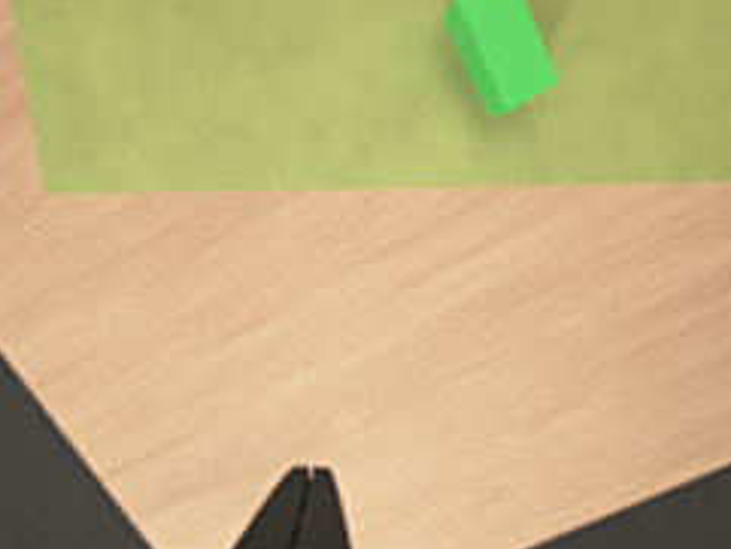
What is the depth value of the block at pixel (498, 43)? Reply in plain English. The camera is 33.4 centimeters from the block at pixel (498, 43).
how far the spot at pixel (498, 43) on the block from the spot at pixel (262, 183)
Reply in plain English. Roughly 16.2 centimeters.
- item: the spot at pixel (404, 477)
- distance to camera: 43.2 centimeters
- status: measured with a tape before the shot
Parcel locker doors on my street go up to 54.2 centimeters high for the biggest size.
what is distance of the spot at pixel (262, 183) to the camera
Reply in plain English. It's 38.7 centimeters away.
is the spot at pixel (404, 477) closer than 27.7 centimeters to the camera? No.
